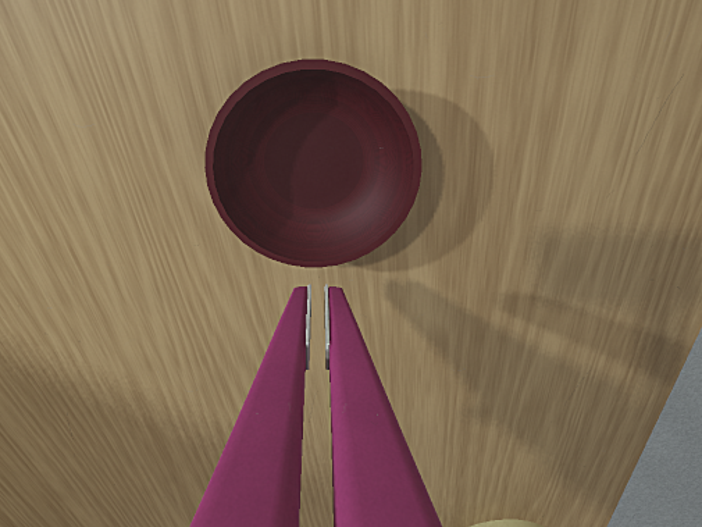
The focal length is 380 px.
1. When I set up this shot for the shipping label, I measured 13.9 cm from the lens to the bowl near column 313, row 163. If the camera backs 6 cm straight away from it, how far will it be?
19.9 cm
